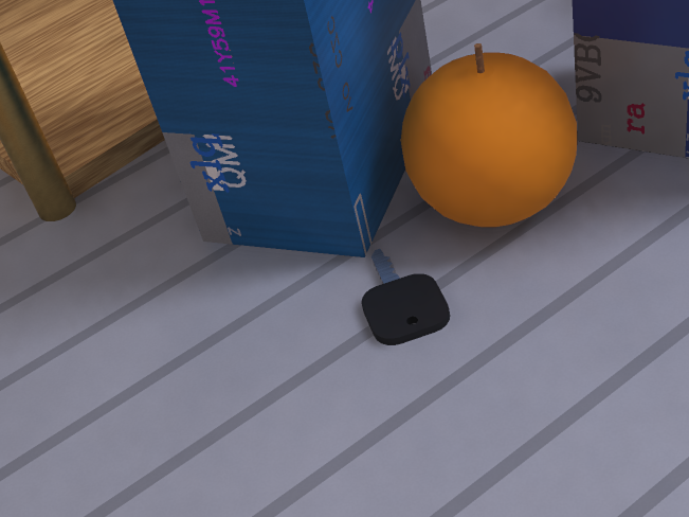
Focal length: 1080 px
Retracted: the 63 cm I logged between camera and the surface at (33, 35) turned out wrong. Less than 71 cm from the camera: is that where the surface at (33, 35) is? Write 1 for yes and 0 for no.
1
